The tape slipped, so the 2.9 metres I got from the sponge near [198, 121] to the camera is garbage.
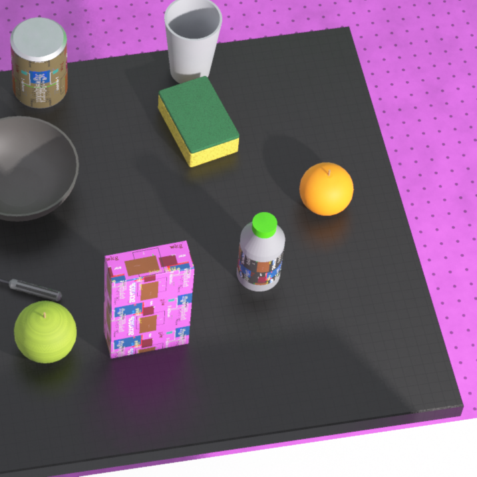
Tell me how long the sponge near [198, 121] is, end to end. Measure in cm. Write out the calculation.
Depth ≈ 262.5 cm
Opposite edges: (179, 84), (218, 157)
Apparent size = sqrt((218 - 179)^2 + (157 - 84)^2) = 83 px
Focal length ≈ 1990 px
Real size = depth * apparent size / focal length = 262.5 * 83 / 1990 = 10.9 cm
